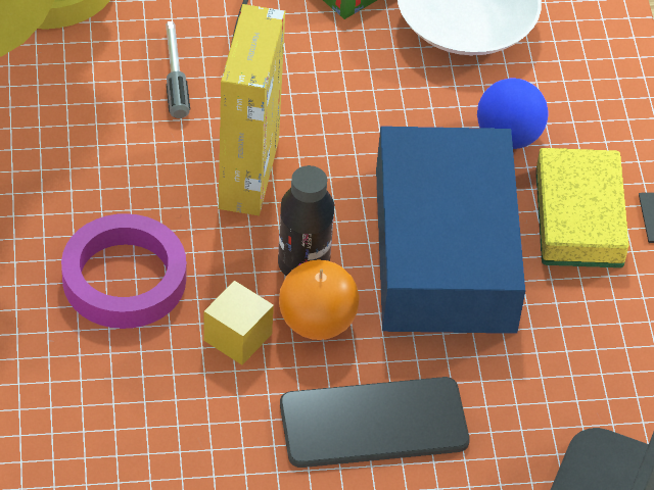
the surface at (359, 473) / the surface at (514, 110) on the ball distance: 0.38m.
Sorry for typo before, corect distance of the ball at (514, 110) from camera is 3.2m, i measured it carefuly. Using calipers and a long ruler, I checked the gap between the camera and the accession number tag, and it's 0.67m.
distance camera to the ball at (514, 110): 3.2m.
